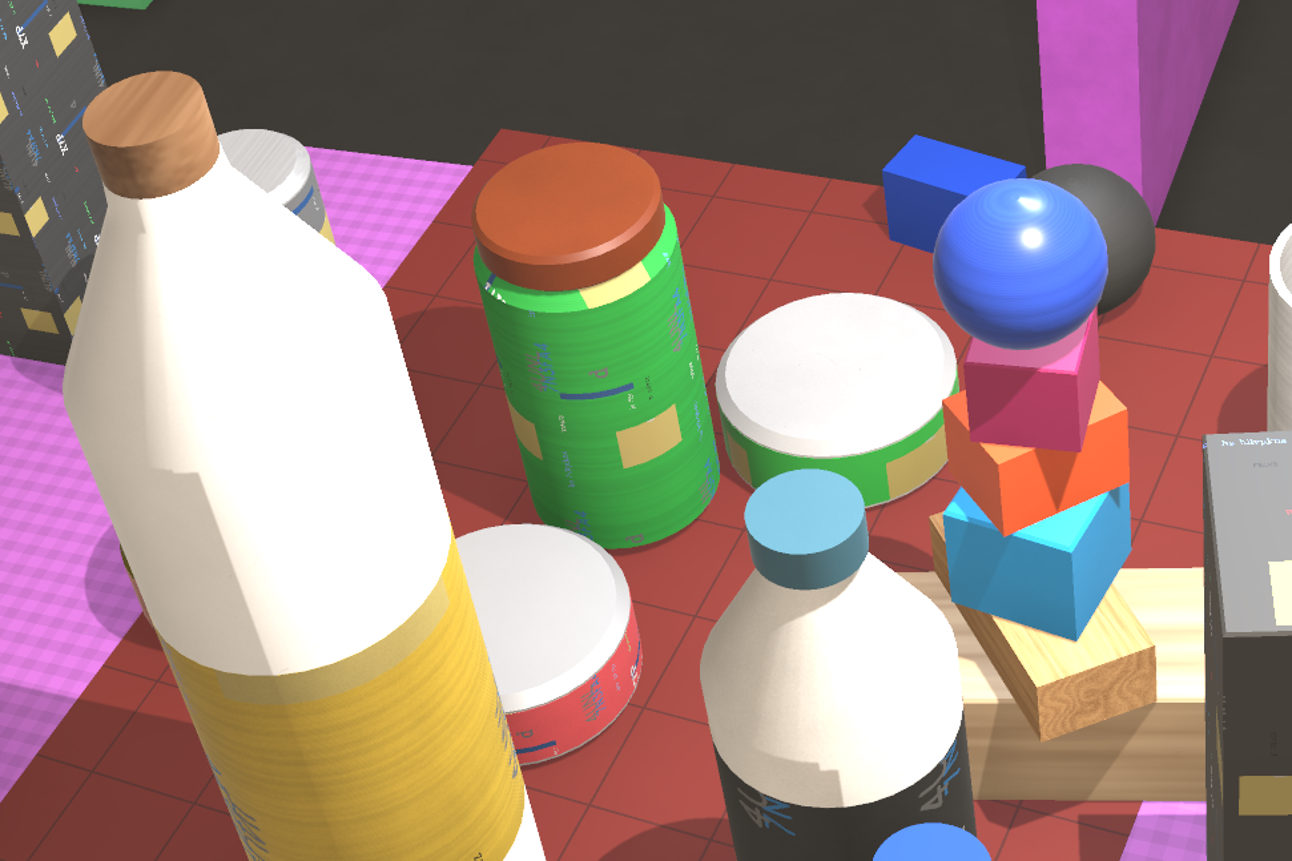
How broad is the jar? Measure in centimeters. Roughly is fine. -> Approximately 7 cm.
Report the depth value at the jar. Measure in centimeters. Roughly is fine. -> Close to 84 cm.
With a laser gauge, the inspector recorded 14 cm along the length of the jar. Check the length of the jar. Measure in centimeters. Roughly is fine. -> 14 cm end to end.
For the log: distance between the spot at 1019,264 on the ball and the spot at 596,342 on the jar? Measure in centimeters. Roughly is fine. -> I get 19 cm.
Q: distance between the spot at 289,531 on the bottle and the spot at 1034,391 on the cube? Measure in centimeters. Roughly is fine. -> Straight line: 20 cm.
